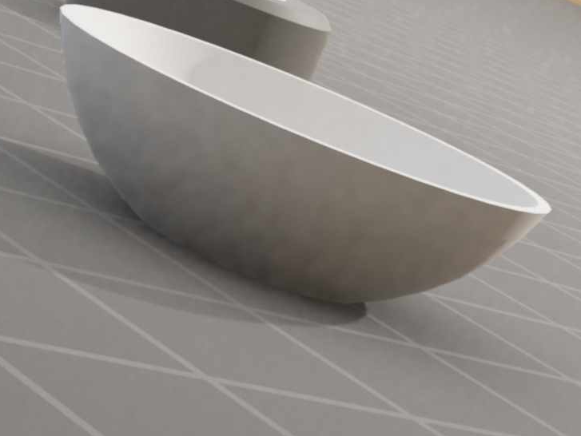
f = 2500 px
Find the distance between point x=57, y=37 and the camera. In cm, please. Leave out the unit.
83.9
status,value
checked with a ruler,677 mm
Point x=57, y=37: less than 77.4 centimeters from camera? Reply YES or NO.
YES
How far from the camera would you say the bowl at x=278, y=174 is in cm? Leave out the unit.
41.9
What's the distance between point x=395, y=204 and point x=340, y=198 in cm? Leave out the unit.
1
